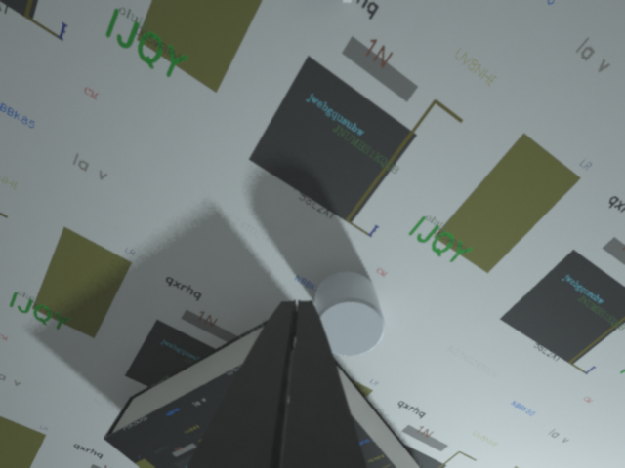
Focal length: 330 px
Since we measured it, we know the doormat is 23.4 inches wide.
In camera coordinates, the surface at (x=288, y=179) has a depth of 6.7 inches.
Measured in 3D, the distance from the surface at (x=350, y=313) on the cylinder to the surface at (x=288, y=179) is 2.9 inches.
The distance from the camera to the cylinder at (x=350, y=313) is 6.5 inches.
